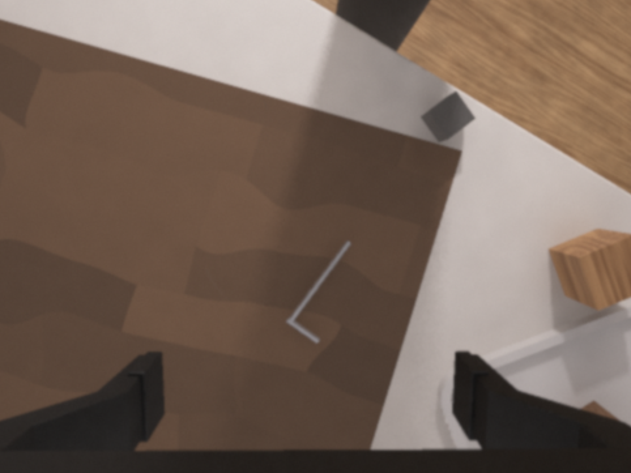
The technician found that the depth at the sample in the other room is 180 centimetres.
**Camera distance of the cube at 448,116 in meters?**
roughly 0.31 metres

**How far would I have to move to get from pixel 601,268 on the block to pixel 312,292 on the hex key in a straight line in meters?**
roughly 0.202 metres

